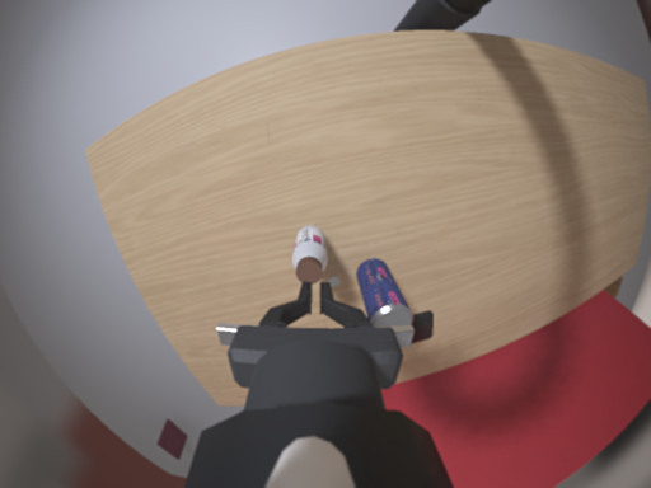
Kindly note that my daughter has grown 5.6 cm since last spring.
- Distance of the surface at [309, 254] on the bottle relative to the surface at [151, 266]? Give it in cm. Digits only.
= 31.4
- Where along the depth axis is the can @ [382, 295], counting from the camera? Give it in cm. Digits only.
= 30.3
